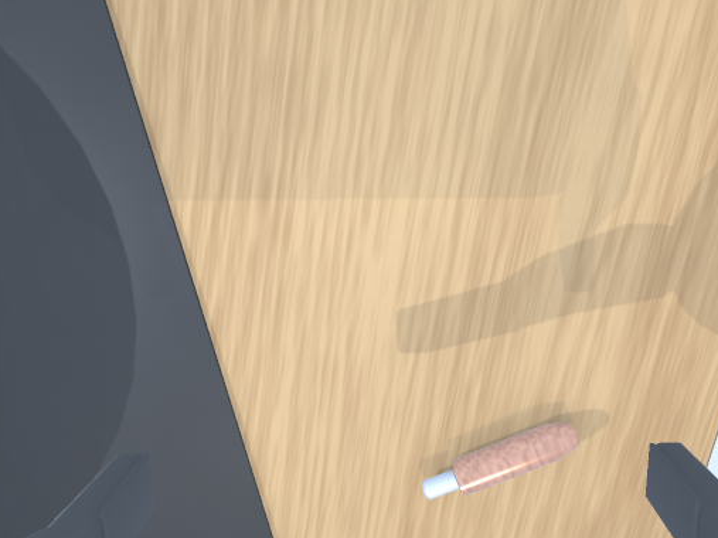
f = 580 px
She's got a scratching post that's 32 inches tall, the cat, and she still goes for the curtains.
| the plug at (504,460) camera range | 6.5 inches |
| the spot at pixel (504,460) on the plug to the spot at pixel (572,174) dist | 3.2 inches |
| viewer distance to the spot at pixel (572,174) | 5.9 inches |
